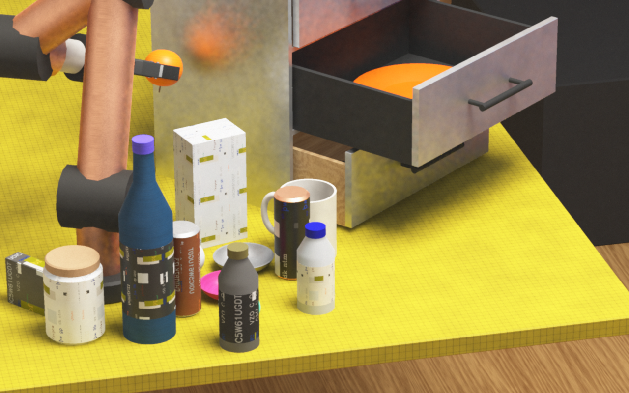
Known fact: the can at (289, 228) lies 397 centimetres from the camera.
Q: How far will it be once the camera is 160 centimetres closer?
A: 237 centimetres
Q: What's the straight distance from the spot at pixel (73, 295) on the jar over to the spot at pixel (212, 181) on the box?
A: 37 centimetres
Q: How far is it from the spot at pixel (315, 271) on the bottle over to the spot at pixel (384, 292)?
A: 14 centimetres
